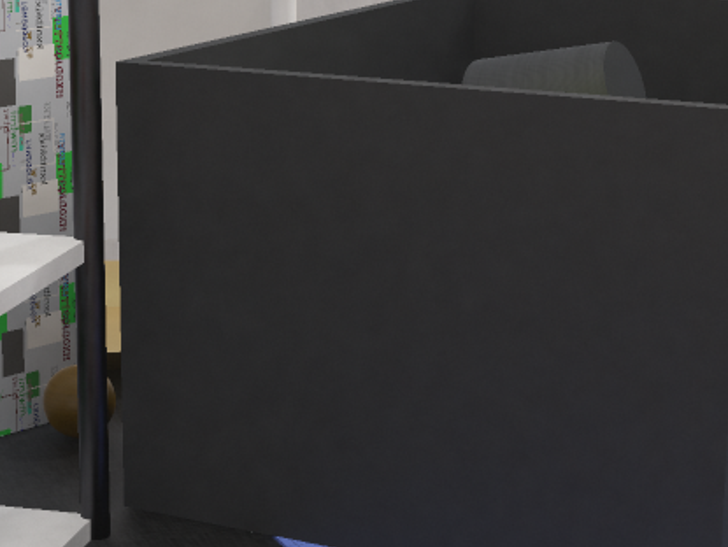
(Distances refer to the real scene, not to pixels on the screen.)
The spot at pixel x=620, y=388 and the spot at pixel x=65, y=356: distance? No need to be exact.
15 inches
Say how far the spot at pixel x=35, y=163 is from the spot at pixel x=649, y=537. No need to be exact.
16 inches
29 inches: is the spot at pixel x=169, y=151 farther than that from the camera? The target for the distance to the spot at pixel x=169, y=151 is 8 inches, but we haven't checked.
yes
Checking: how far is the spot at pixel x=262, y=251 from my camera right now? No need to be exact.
38 inches
